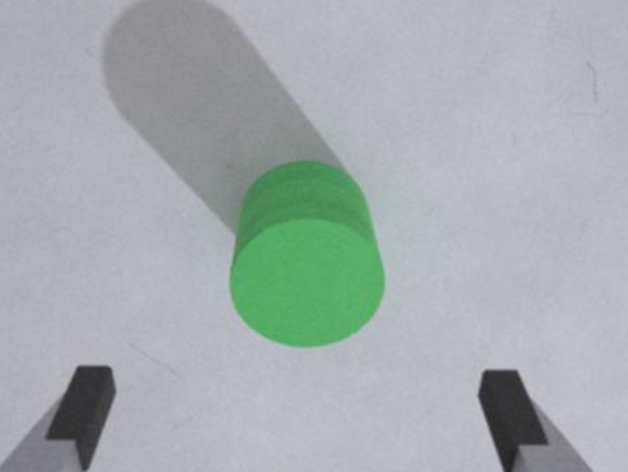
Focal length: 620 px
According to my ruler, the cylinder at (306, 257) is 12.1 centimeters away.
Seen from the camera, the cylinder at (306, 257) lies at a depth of 12.1 centimeters.
